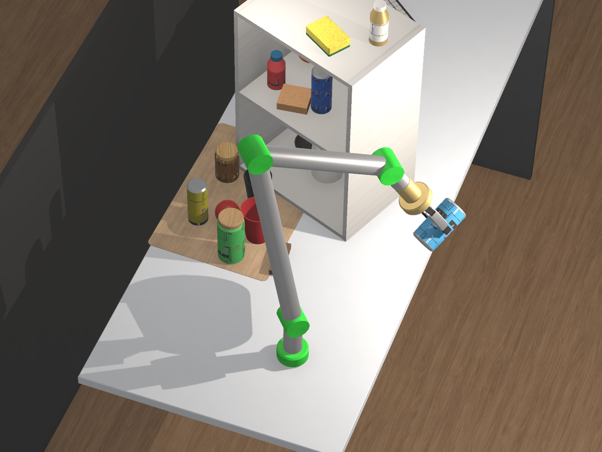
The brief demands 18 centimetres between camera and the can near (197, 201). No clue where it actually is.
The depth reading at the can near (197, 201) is 572 centimetres.
